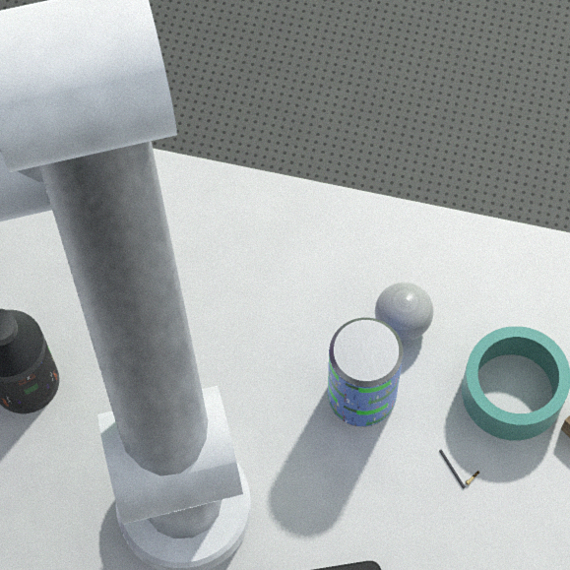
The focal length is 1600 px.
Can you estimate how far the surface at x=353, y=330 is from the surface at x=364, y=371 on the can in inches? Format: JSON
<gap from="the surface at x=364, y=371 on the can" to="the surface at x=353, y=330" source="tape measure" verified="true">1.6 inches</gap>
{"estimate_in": 1.6}
